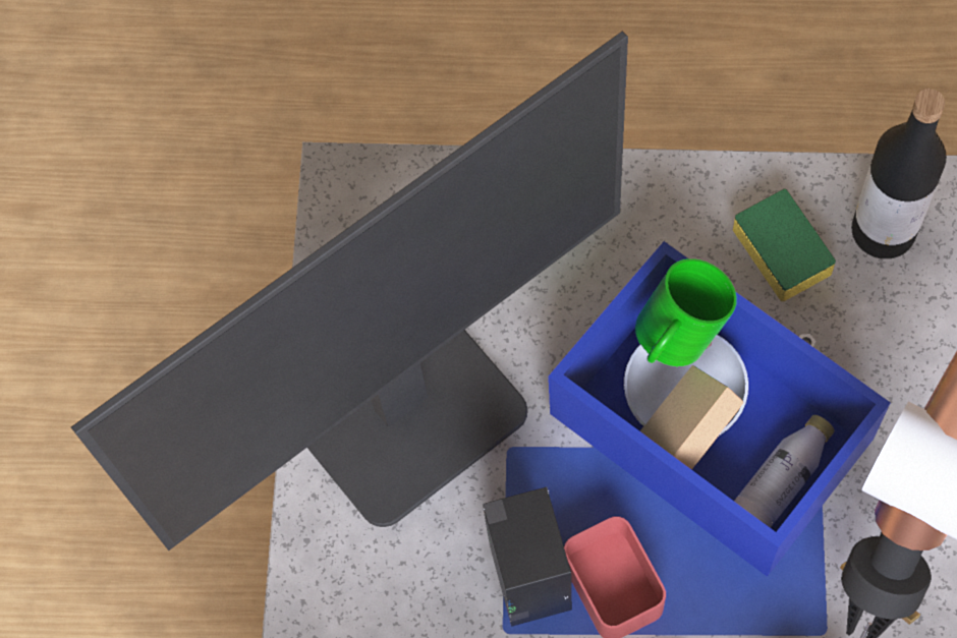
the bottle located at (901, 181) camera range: 1.9 m
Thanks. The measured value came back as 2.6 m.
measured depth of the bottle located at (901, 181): 2.6 m
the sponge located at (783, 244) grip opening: 0.1 m
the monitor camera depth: 2.4 m
